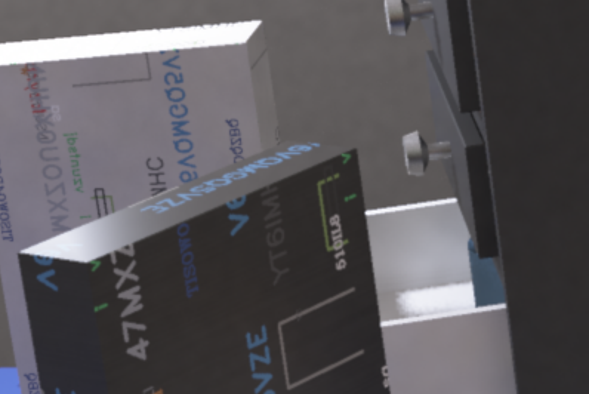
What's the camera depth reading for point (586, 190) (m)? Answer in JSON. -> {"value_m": 1.91}
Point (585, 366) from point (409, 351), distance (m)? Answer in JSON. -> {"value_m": 0.11}
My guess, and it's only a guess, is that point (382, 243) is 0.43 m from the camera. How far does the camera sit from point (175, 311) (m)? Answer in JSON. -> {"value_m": 1.75}
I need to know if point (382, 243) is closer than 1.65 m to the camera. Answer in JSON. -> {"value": false}
